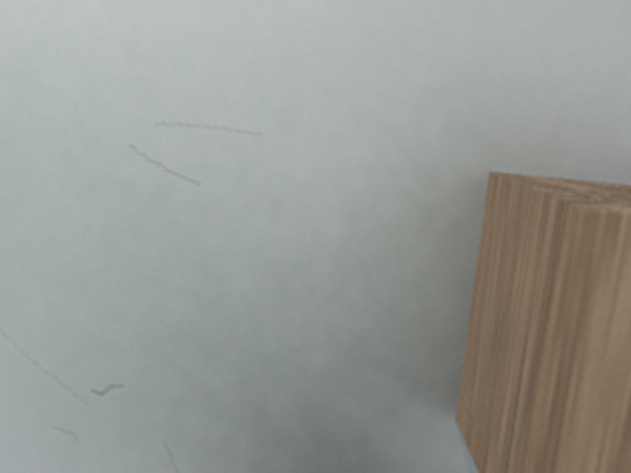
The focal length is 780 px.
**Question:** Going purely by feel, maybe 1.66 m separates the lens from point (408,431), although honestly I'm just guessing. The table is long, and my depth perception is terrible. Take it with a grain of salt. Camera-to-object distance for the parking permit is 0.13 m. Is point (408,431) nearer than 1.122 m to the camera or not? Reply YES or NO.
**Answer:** YES

